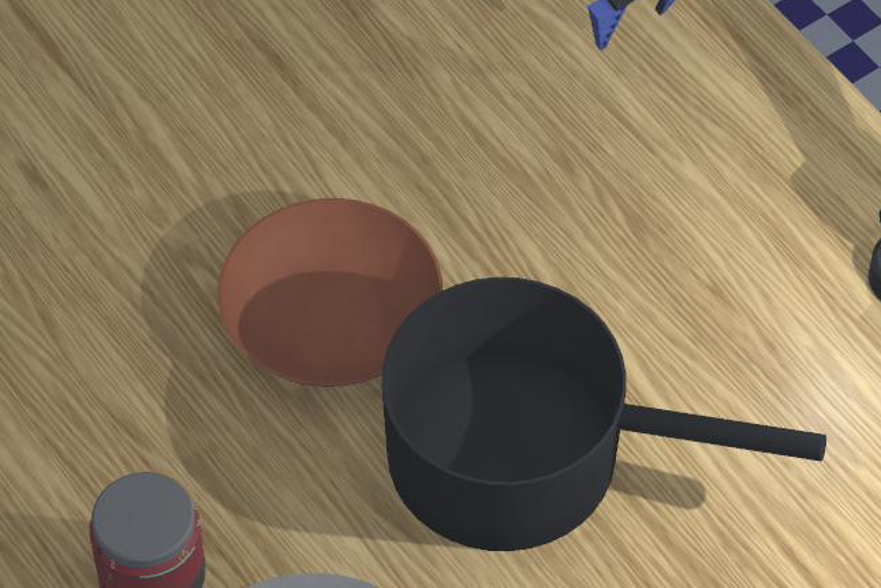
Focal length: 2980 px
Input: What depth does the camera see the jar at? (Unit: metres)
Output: 2.35 m
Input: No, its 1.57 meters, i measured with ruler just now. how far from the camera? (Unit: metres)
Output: 1.57 m
